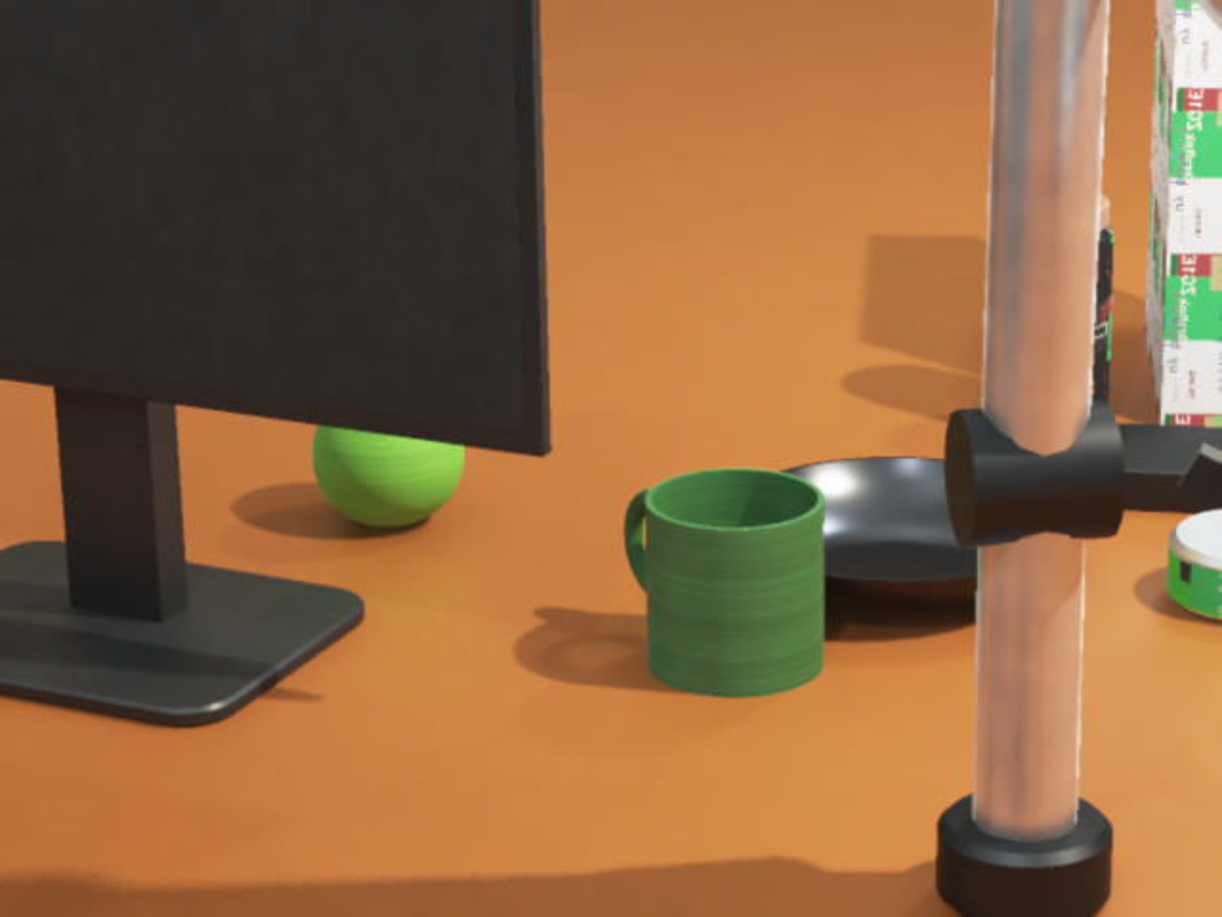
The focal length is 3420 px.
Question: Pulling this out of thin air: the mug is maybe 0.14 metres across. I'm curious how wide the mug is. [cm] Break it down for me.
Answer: Depth ~ 165.4 cm
Edges: (638, 582), (823, 582)
Span in pixels = 823 - 638 = 185 px
Real span = depth * span in pixels / focal length = 165.4 * 185 / 3420 = 8.9 cm
